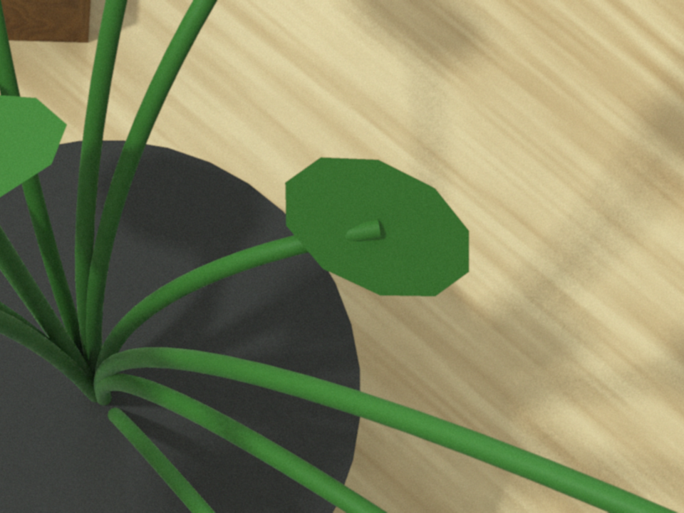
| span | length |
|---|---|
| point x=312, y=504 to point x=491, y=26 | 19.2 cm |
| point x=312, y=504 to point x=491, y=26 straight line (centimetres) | 19.2 |
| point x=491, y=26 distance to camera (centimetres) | 53.3 |
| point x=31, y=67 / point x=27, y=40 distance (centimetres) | 0.8 |
